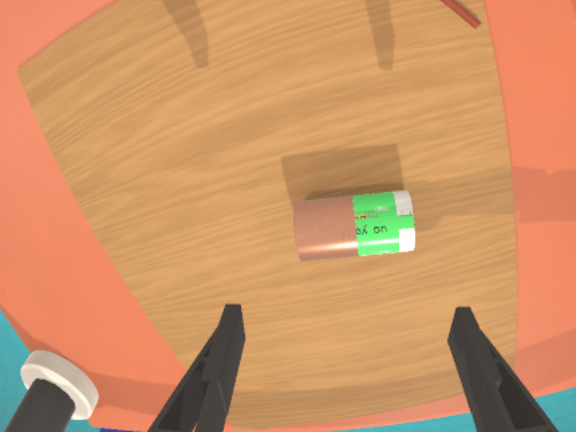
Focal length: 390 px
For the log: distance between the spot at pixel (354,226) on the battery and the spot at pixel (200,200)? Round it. 9 centimetres.
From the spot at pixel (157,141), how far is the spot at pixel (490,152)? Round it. 19 centimetres.
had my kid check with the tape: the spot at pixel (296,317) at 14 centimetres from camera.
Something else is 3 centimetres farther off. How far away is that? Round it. 17 centimetres.
